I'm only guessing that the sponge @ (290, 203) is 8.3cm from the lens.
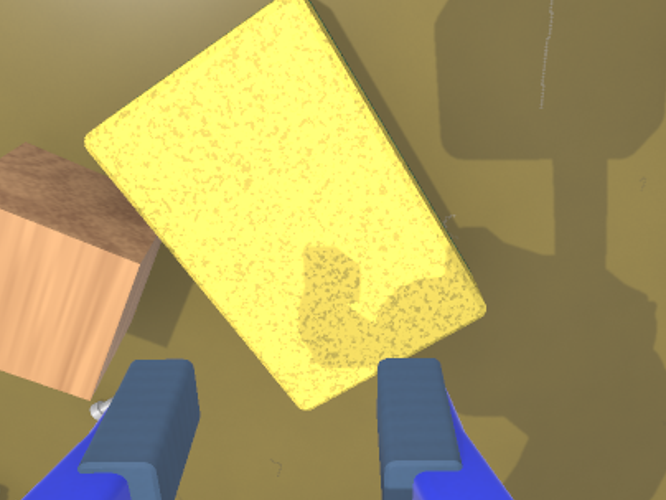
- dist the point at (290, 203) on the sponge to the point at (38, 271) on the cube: 6.6cm.
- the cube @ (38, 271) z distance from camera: 17.7cm.
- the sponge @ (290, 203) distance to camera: 18.8cm.
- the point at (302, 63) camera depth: 17.5cm.
